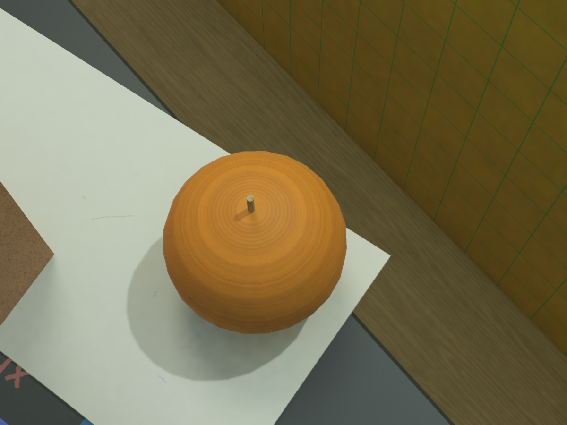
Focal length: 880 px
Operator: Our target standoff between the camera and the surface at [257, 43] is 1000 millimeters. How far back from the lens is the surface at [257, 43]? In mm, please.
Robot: The surface at [257, 43] sits 1218 millimeters from the camera.
